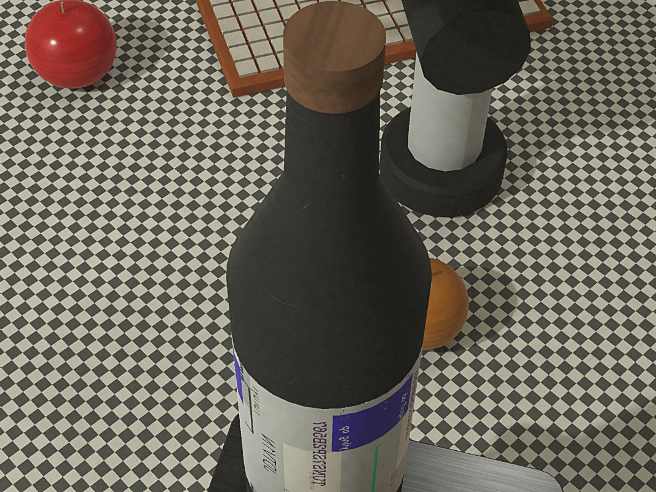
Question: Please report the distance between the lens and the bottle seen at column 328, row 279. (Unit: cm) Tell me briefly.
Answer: The bottle seen at column 328, row 279 sits 38.6 centimetres from the camera.

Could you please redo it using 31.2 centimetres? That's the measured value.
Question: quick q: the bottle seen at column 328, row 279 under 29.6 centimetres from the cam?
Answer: No.

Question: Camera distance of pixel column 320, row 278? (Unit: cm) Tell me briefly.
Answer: Seen from the camera, pixel column 320, row 278 lies at a depth of 31.2 centimetres.

